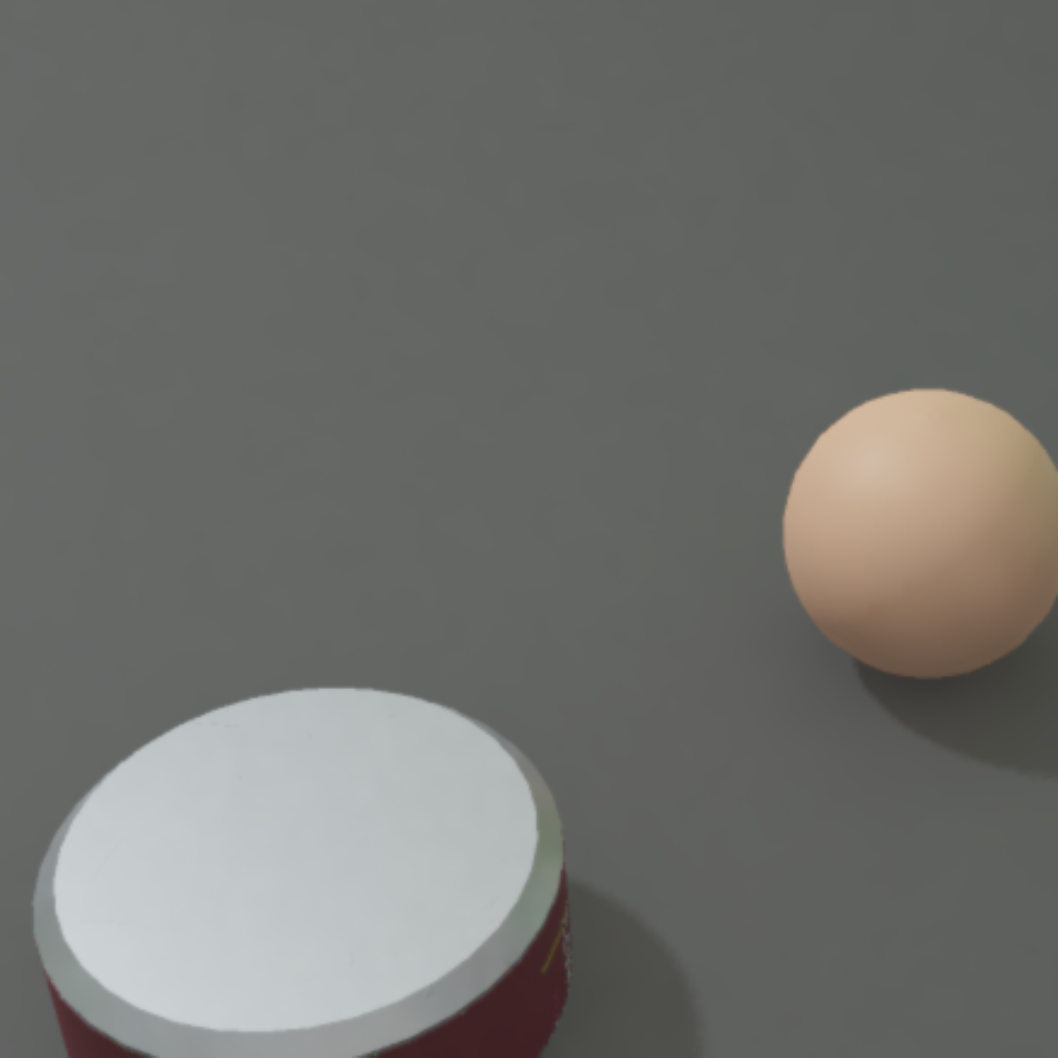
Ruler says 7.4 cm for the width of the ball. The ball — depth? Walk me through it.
Real size ≈ 7.4 cm (from the question)
Edge pixels: (810, 455), (1048, 613)
Size in pixels = √((1048 - 810)² + (613 - 455)²) = 286 px
Focal length ≈ 2200 px
Distance = focal length × real size / size in pixels = 2200 × 7.4 / 286 = 56.9 cm
